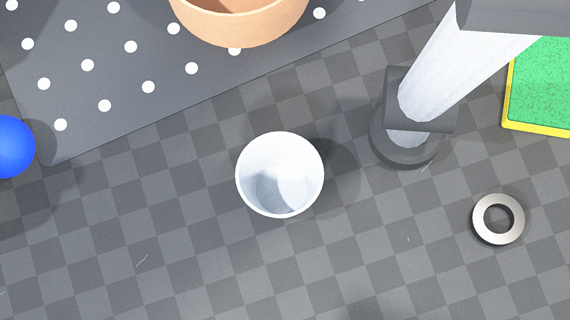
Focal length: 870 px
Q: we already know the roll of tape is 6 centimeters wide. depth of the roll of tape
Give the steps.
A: Physical span = 6.0 cm (from the question)
Edges: (477, 239), (516, 201)
Apparent span = sqrt((516 - 477)^2 + (239 - 201)^2) = 54 px
Distance from the camera = focal length * physical span / apparent span = 870 * 6.0 / 54 = 96.7 cm
